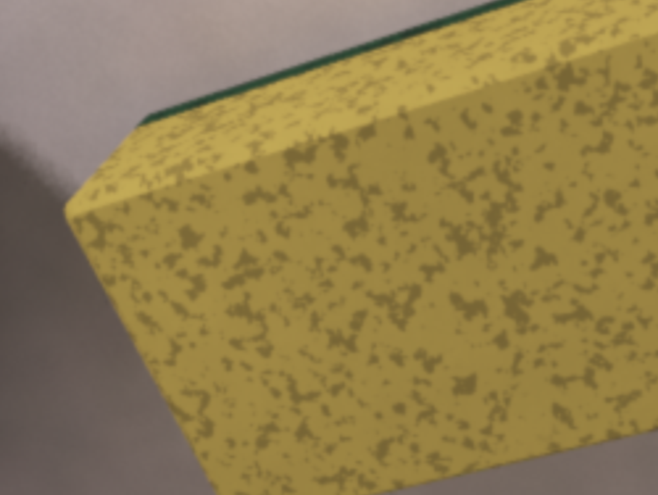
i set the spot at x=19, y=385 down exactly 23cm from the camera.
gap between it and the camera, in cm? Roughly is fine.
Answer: I'll go with the given 23cm.
